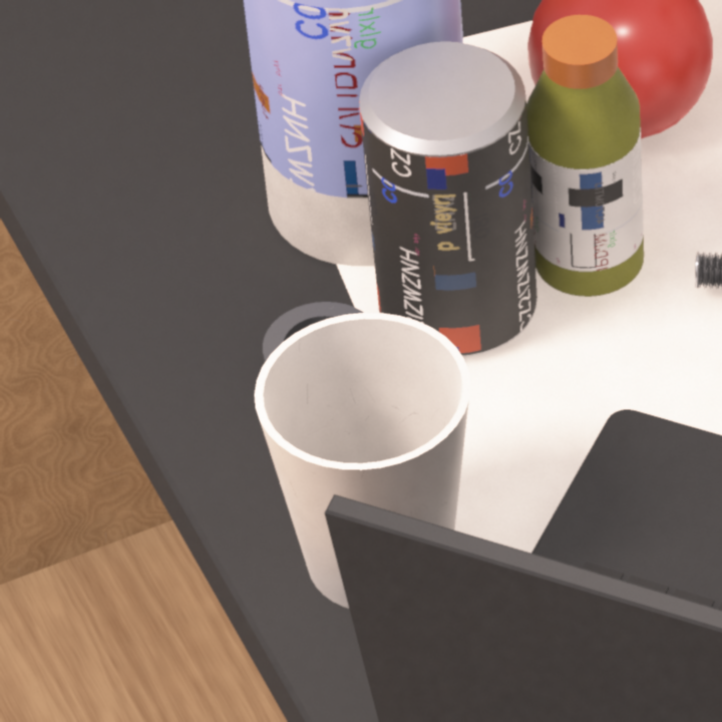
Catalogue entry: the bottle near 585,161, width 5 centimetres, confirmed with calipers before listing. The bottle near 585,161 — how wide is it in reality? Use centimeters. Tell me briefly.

5 centimetres

